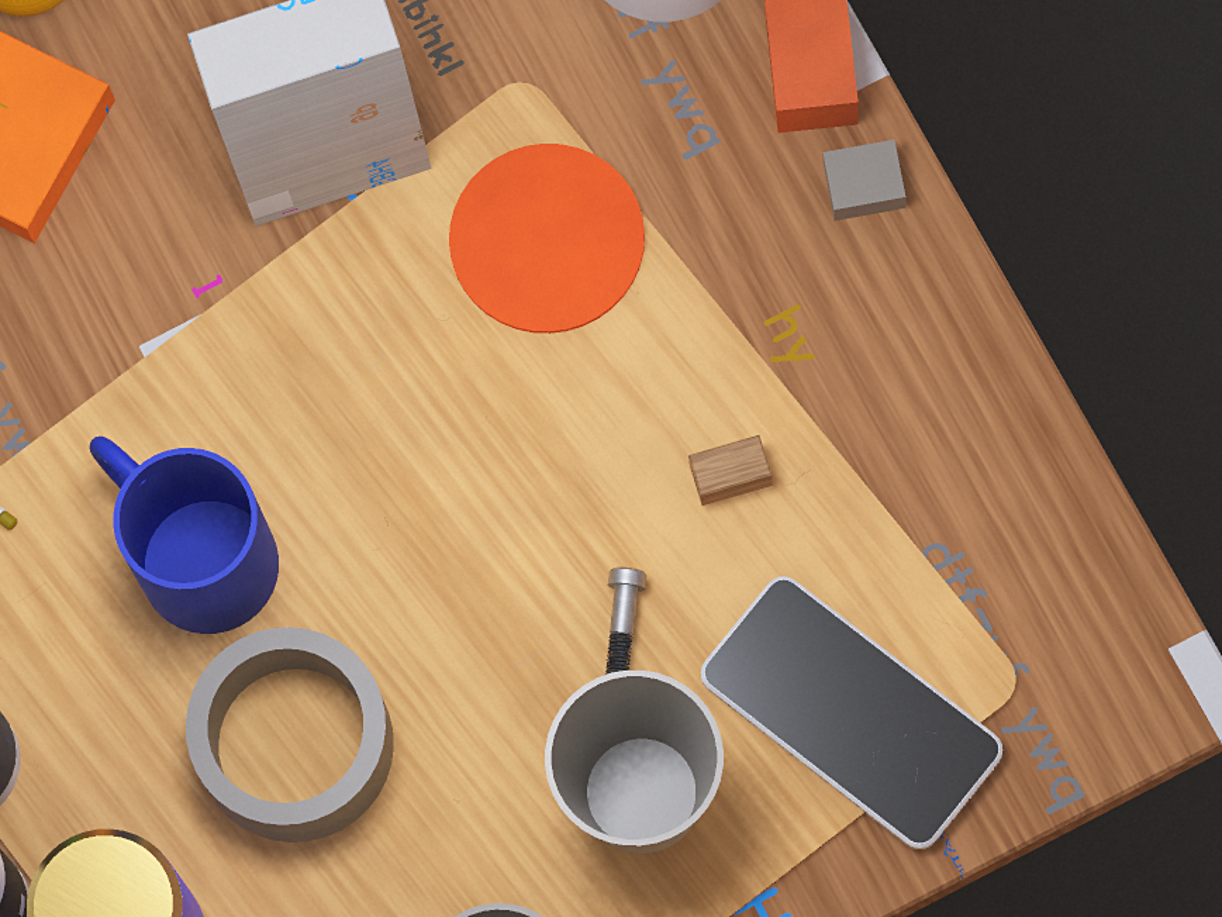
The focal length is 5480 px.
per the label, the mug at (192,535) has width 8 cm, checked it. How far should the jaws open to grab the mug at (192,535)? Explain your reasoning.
Physical size = 8.0 cm, as given
There's nothing to calculate: the width is 8.0 cm.
